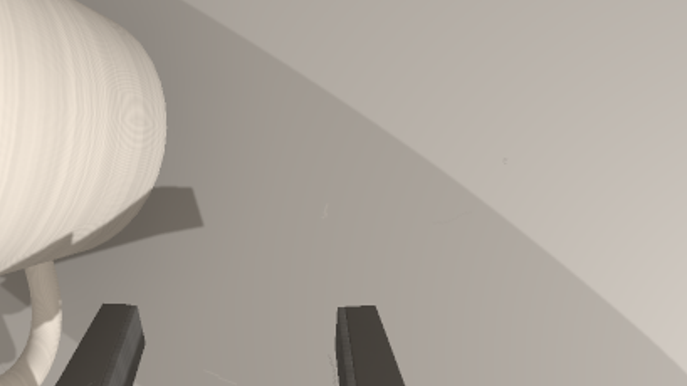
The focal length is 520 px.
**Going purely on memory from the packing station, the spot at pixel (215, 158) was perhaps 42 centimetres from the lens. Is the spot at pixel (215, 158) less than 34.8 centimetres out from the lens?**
Yes

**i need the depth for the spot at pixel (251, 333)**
Around 16 centimetres

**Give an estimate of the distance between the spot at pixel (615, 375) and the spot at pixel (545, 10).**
Around 12.1 centimetres

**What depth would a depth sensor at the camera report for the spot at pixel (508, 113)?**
Around 15.2 centimetres

